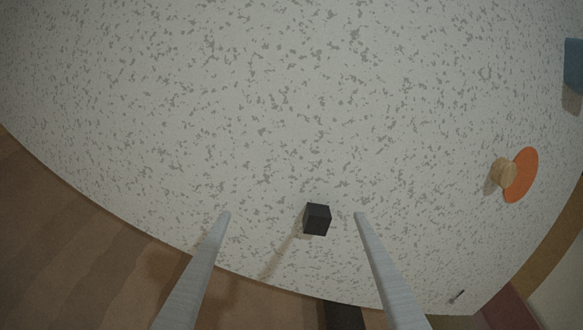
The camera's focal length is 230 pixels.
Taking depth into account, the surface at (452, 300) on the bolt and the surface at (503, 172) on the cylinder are 31.4 cm apart.
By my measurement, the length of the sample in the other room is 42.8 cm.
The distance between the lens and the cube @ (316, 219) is 23 cm.
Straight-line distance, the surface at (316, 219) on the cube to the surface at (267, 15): 20.1 cm.
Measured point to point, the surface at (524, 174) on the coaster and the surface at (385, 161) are 27.1 cm apart.
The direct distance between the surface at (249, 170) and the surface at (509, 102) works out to 33.9 cm.
